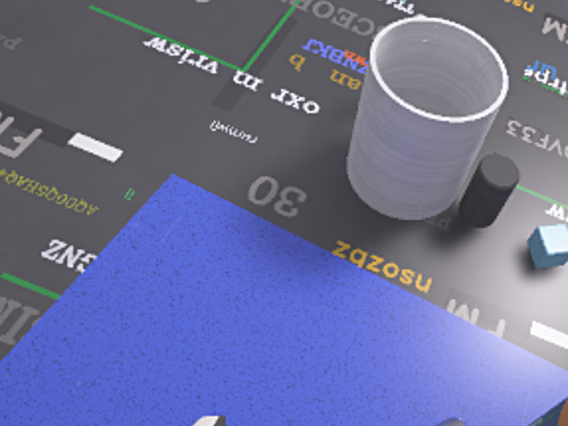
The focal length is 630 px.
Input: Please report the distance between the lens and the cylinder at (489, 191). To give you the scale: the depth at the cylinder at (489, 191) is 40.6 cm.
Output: 40.6 cm
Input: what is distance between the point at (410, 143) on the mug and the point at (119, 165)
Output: 19.9 cm
